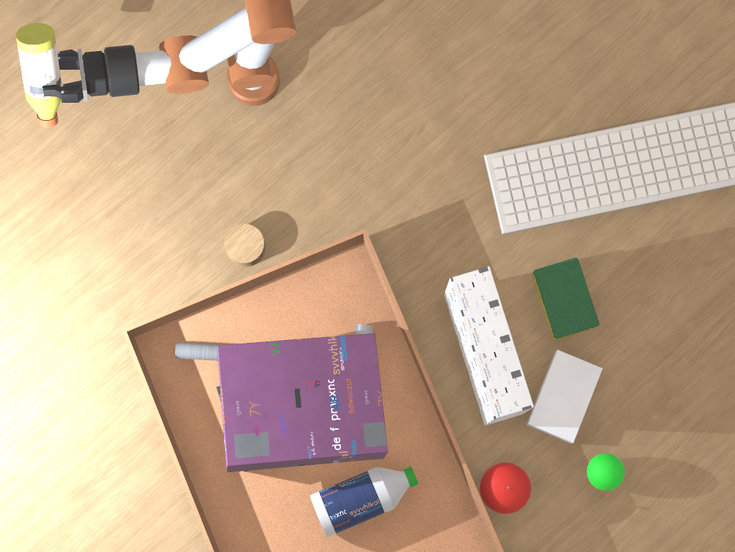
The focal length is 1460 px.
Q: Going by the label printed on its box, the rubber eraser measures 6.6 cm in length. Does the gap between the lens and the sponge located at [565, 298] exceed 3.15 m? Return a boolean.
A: false
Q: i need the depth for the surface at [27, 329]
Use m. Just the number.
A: 2.28
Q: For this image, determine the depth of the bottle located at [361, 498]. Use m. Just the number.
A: 2.17
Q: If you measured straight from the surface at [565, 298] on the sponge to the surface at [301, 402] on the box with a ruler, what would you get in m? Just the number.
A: 0.45
